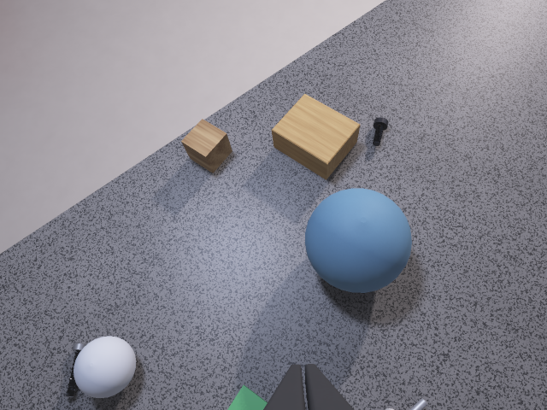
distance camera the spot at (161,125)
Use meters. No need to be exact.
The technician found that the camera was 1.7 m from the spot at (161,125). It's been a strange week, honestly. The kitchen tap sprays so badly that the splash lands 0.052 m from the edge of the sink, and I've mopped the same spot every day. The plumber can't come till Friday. 1.7 m
